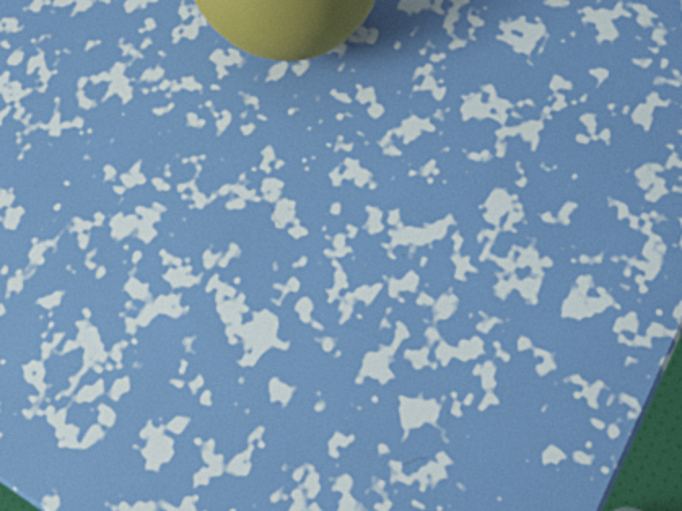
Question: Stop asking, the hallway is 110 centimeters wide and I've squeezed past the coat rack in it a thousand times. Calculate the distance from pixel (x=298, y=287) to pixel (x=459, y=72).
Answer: About 8.9 centimeters.

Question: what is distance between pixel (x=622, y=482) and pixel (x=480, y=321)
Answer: About 99.2 centimeters.

